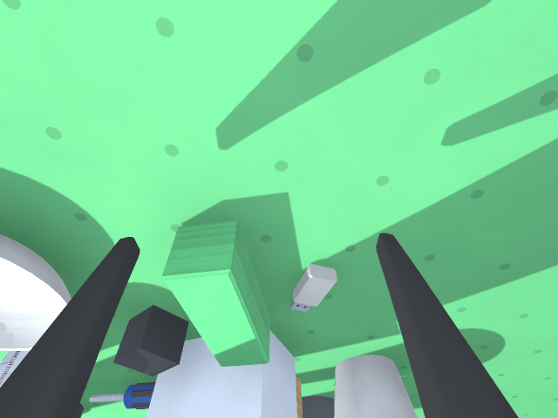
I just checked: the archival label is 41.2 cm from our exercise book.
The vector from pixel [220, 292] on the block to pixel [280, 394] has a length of 12.3 cm.
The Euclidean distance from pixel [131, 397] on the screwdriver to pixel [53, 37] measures 31 cm.
